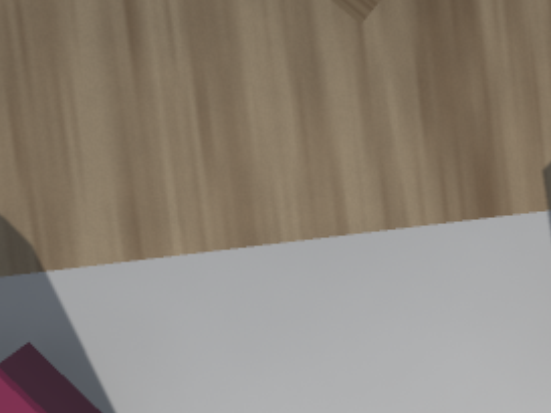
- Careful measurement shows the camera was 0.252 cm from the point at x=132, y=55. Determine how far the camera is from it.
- About 0.252 m, going by the photo. Is 0.252 cm a typo?
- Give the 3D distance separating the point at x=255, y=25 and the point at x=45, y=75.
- 0.064 m
